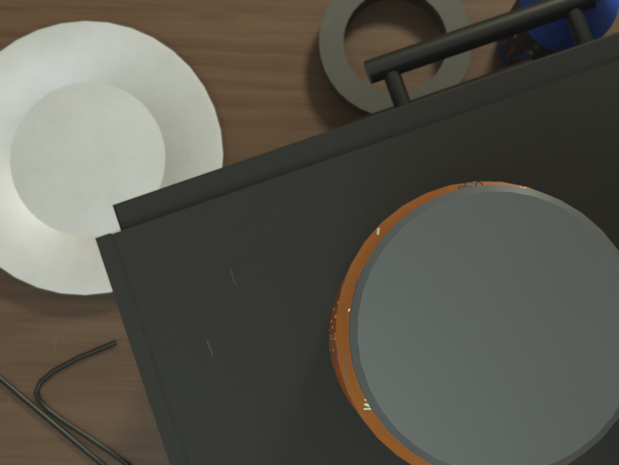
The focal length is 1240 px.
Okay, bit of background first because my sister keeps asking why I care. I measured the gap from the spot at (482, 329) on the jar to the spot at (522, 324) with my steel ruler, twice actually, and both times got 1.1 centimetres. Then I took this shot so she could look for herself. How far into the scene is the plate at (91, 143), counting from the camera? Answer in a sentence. It's 92.9 centimetres away.
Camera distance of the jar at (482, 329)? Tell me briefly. 33.2 centimetres.
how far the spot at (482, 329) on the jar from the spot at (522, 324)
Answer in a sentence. I get 1.1 centimetres.
